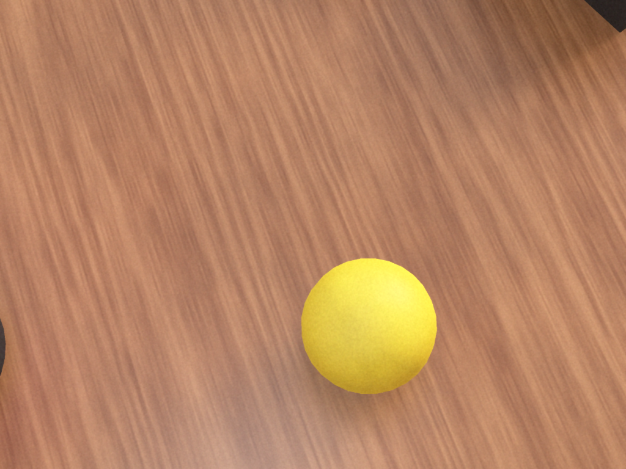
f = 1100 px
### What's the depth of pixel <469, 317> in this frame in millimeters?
346

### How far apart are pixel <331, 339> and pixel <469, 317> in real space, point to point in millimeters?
58

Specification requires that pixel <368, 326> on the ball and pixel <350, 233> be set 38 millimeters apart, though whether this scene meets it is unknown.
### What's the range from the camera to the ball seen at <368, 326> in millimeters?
304

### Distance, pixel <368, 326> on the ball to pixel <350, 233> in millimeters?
59

